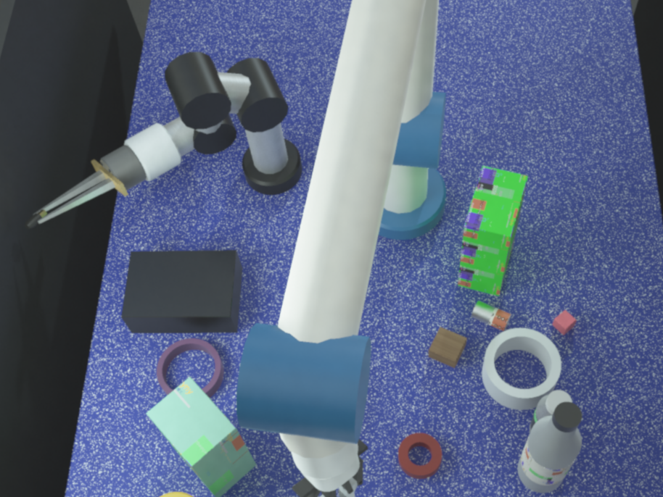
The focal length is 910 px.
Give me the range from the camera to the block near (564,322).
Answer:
Its depth is about 1270mm.
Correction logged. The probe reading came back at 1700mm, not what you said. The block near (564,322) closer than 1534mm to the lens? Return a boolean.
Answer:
False
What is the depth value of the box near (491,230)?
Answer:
1571mm.
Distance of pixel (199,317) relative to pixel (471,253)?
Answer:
523mm
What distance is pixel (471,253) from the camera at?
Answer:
That's 1655mm.
